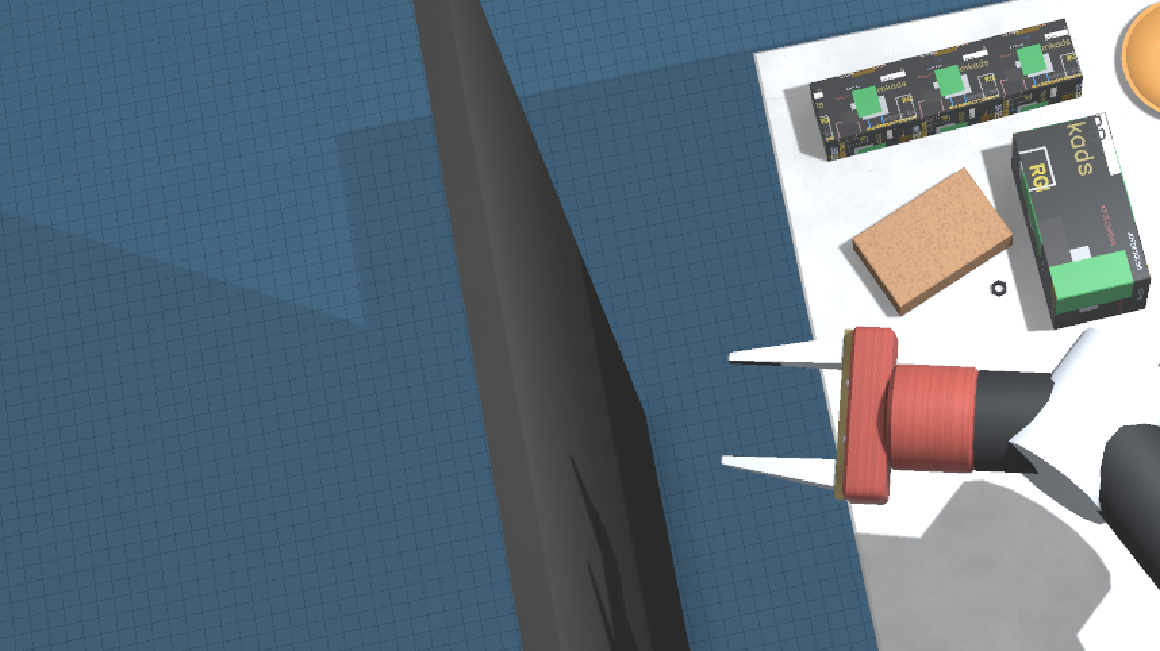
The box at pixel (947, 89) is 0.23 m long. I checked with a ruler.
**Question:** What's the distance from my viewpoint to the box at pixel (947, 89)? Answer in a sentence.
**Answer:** The camera is 2.6 m from the box at pixel (947, 89).

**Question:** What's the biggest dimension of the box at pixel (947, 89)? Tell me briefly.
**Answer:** 0.23 m end to end.

